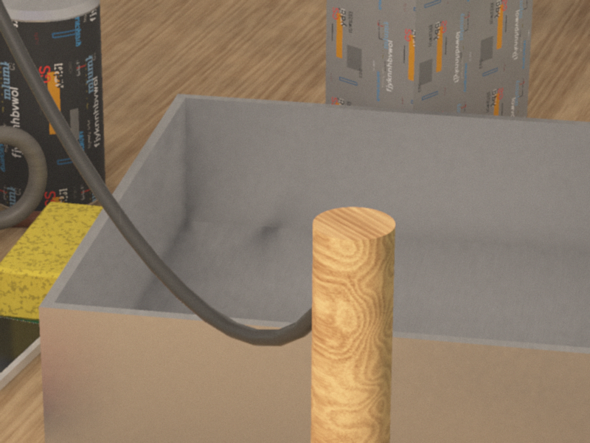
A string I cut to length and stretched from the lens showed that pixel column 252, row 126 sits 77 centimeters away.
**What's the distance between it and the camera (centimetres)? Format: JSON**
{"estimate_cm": 77}

